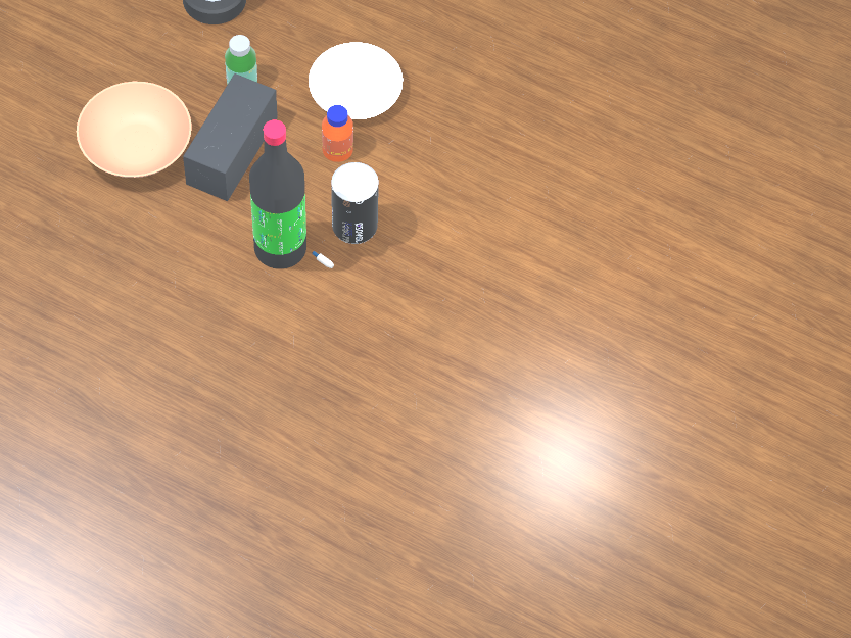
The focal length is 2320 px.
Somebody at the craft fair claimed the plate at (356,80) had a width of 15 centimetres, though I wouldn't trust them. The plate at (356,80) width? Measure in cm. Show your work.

Distance ≈ 347.2 cm
Opposite edges: (312, 66), (398, 93)
Size in the image = √((398 - 312)² + (93 - 66)²) = 90 px
Real size = distance × size in the image / focal length = 347.2 × 90 / 2320 = 13.5 cm
